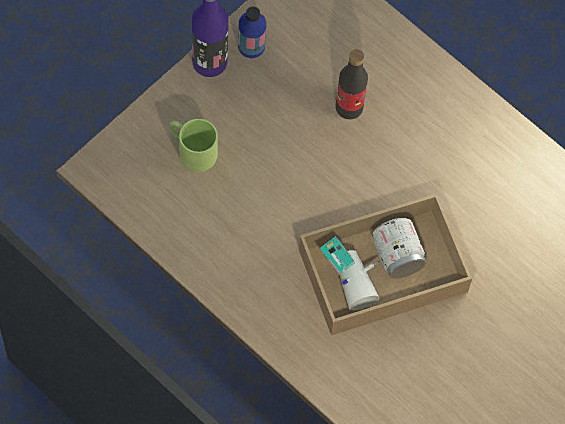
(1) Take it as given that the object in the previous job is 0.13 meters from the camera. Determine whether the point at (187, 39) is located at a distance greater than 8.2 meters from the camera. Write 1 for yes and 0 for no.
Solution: 0
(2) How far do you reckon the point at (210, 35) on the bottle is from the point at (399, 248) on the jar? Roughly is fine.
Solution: 0.6 meters
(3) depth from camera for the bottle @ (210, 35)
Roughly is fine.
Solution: 4.3 meters
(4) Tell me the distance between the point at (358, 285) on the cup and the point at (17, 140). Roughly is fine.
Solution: 1.3 meters
